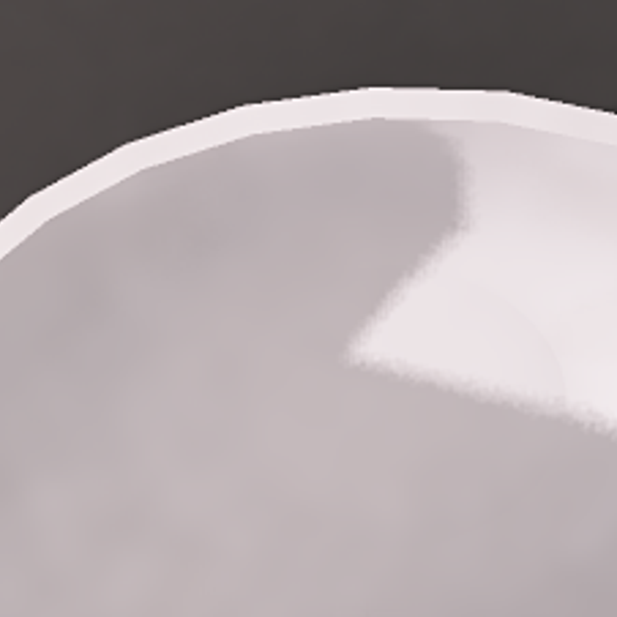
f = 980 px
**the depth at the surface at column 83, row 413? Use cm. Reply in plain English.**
The surface at column 83, row 413 sits about 15.5 cm away.

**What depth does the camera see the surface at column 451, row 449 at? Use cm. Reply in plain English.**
Its depth is about 16.7 cm.

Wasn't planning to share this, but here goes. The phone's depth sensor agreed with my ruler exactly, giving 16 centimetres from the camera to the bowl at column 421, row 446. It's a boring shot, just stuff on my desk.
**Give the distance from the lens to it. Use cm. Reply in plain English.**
16 cm, going by the figure you gave.

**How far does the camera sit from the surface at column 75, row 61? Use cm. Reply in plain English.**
That's 13.2 cm.

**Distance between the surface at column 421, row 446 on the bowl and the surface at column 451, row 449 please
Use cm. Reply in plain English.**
Straight line: 0.5 cm.

